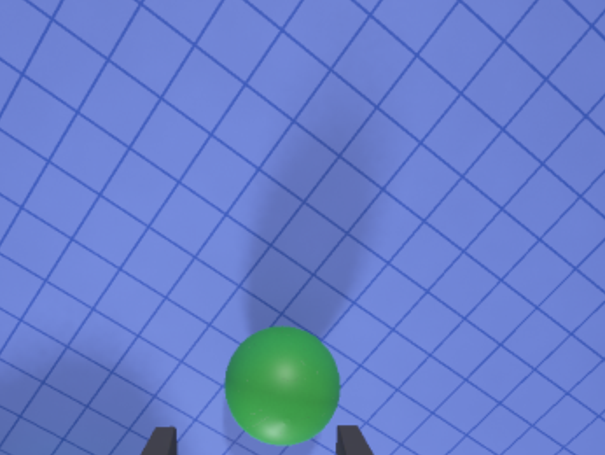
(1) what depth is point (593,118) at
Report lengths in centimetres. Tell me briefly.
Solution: About 17.5 cm from the camera.
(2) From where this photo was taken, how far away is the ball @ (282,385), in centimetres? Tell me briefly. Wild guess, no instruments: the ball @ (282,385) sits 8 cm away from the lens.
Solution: Close to 14.9 cm.
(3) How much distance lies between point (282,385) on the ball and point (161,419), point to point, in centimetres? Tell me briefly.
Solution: 7.1 cm
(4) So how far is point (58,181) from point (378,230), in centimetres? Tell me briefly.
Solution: About 11 cm.
